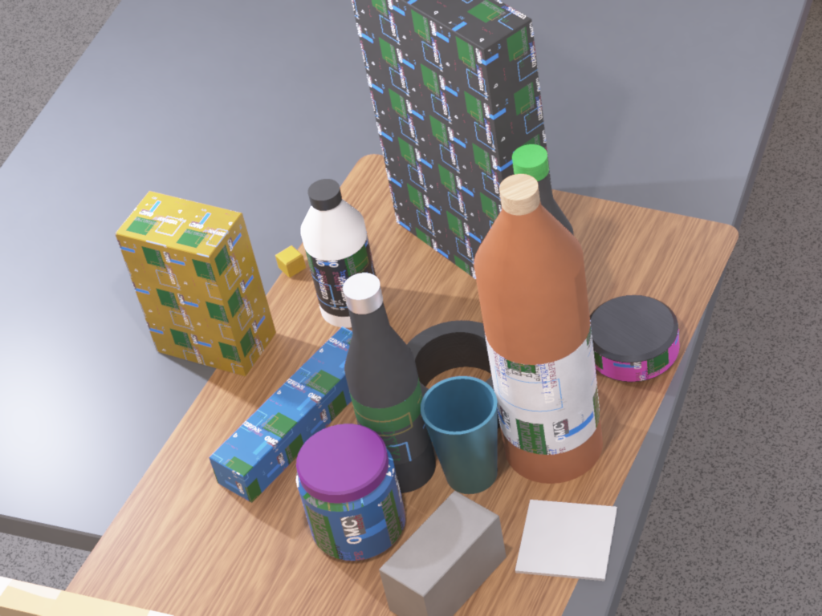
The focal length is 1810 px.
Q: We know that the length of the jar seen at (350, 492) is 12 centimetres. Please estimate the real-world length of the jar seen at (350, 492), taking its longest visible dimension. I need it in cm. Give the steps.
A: Actual span ≈ 12.0 cm (as stated)
There's nothing to calculate: the length is 12.0 cm.
